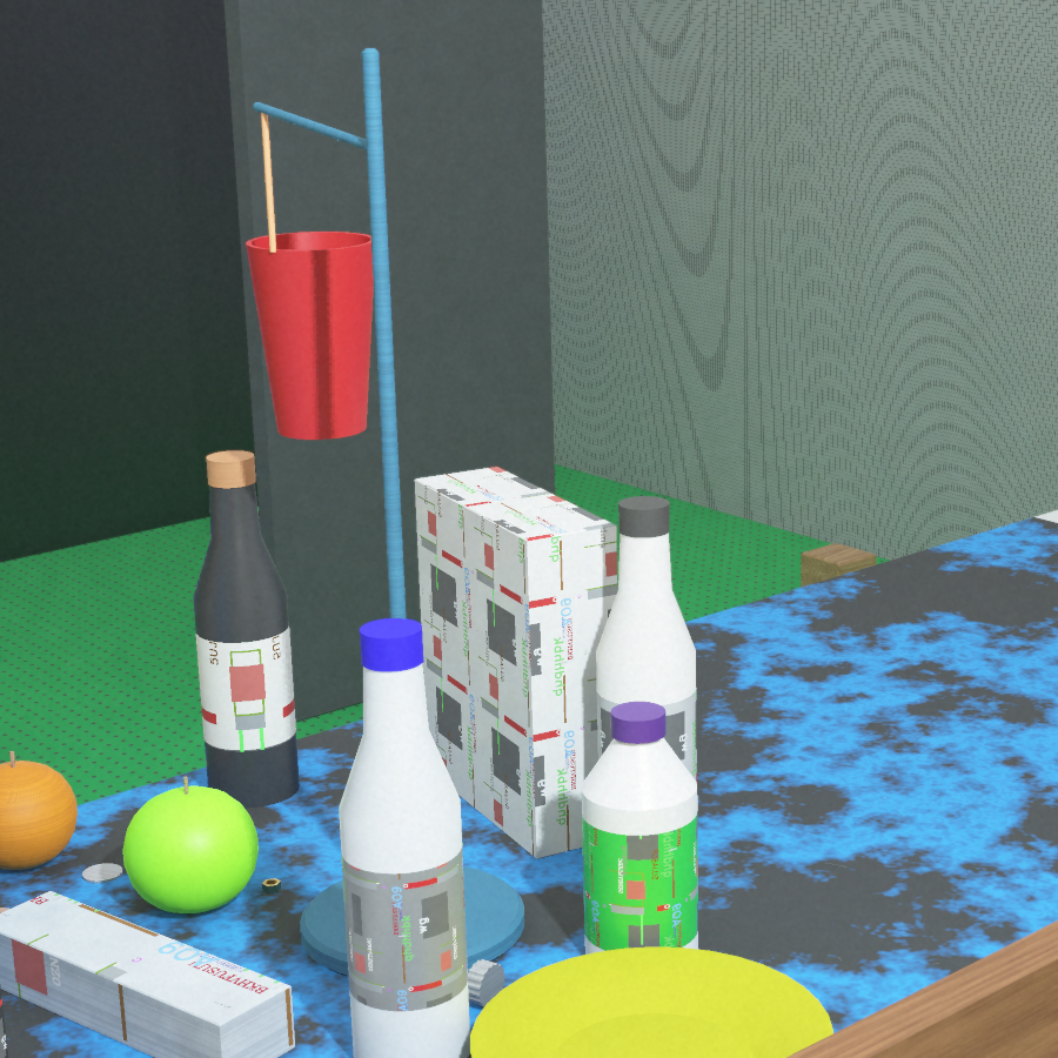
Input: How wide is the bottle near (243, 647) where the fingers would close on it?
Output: ~0.2 ft
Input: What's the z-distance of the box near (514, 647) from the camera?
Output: ~4.2 ft
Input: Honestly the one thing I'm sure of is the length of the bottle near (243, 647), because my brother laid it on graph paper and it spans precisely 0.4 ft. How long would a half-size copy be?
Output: 0.2 ft
